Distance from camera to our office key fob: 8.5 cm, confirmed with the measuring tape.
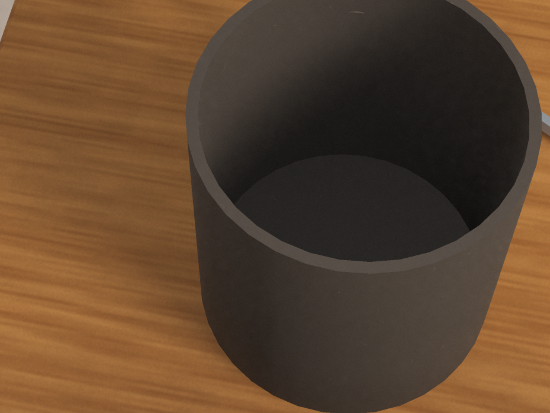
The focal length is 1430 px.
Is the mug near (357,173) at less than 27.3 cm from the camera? Nope
